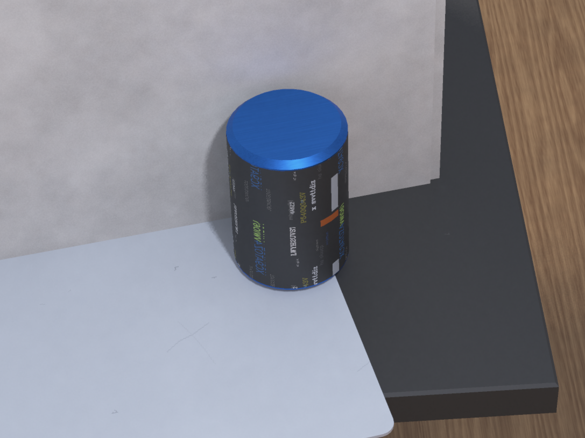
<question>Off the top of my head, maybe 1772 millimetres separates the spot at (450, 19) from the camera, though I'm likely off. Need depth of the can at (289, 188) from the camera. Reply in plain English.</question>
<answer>1167 millimetres from the camera.</answer>
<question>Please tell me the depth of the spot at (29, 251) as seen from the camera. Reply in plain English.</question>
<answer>Close to 1260 millimetres.</answer>
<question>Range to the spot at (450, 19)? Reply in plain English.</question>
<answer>About 1432 millimetres from the camera.</answer>
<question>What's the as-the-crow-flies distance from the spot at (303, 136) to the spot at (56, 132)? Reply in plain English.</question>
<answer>I'd say 153 millimetres.</answer>
